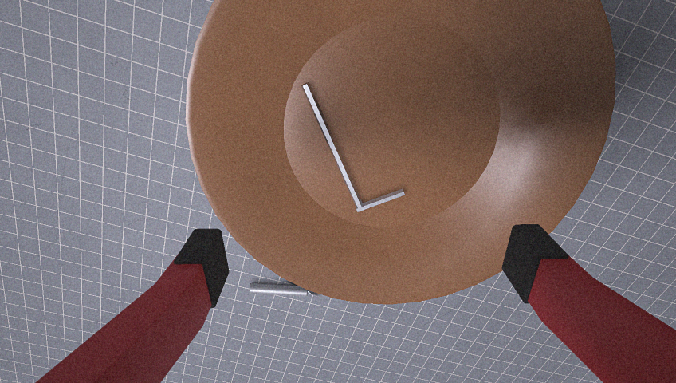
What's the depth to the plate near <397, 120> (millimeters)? The plate near <397, 120> sits about 185 mm away.
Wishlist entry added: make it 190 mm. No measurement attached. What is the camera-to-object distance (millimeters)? I'd estimate 185 mm.
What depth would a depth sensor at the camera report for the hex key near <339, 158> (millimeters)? Looks like 190 mm.
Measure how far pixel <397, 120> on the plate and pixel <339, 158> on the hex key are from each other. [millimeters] Around 37 mm, point to point.
